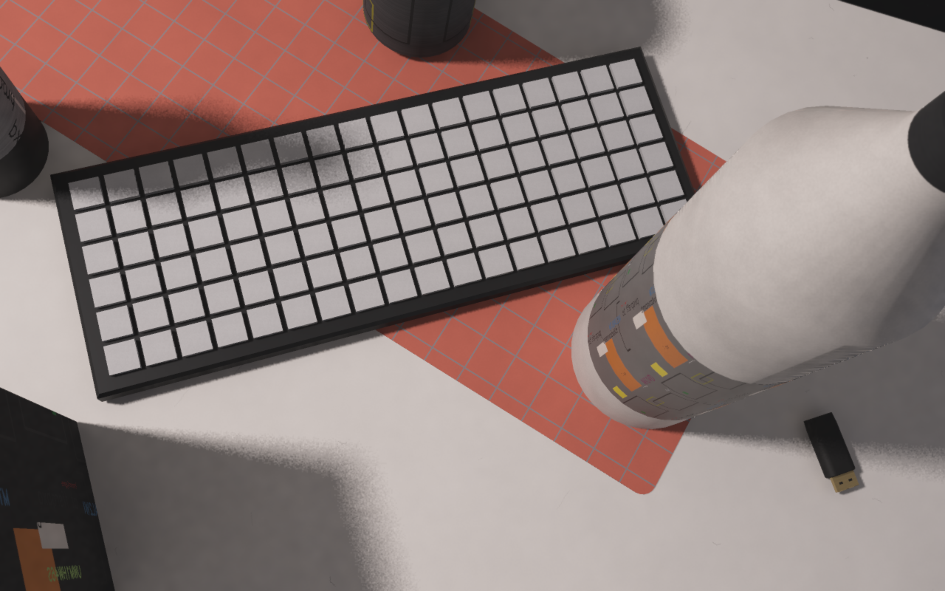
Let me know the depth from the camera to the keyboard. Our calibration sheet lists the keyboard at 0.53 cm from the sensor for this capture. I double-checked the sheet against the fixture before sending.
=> It looks closer to 0.532 m, so I'd double-check that 0.53 cm.
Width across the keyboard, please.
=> 0.131 m.
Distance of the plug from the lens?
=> 0.535 m.
